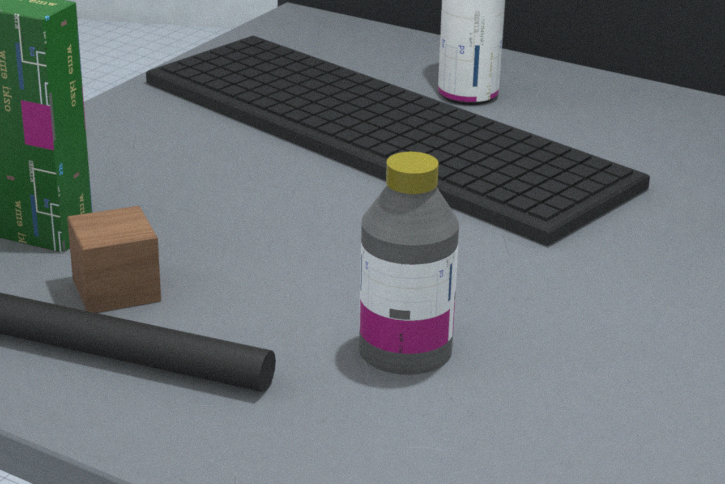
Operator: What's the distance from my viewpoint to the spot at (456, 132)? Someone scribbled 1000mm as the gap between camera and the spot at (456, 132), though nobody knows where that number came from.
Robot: 1151mm
